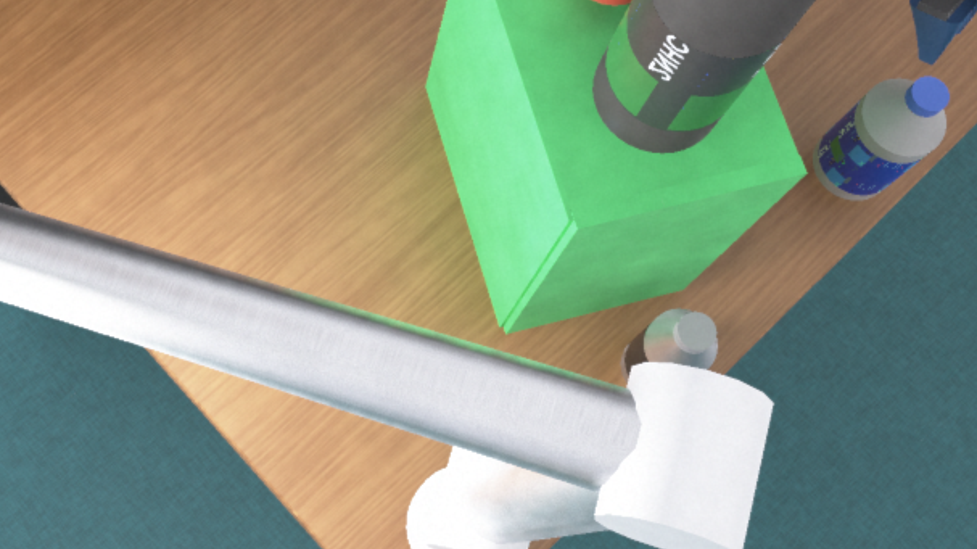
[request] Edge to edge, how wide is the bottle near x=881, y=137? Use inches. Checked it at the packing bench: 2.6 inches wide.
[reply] 2.6 inches
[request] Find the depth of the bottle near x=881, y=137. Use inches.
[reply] 44.3 inches
